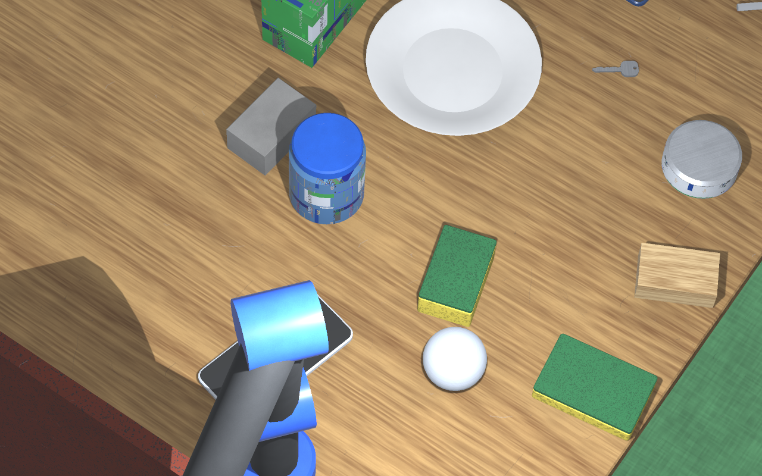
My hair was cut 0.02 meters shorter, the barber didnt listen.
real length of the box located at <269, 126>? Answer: 0.1 meters
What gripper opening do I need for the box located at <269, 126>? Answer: 0.06 meters
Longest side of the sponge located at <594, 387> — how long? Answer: 0.11 meters
